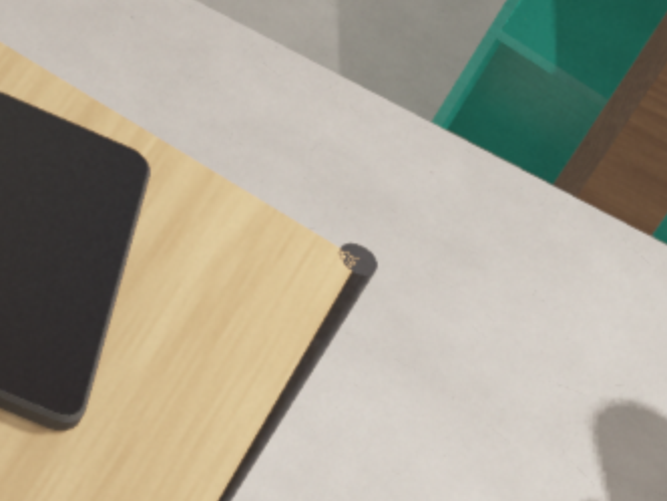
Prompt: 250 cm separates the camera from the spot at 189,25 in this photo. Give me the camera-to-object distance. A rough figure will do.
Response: 250 cm

